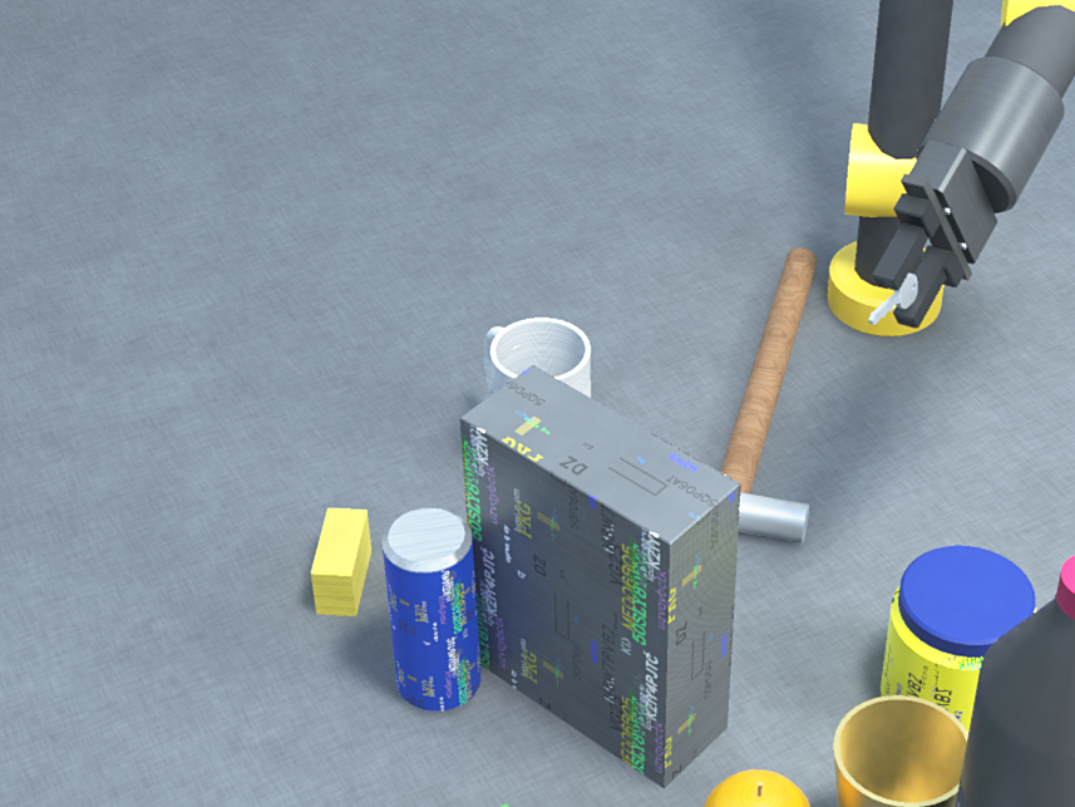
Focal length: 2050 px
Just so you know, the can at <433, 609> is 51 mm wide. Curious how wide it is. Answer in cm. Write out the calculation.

True span ≈ 5.1 cm, as given
No estimate is needed, so the answer is 5.1 cm.
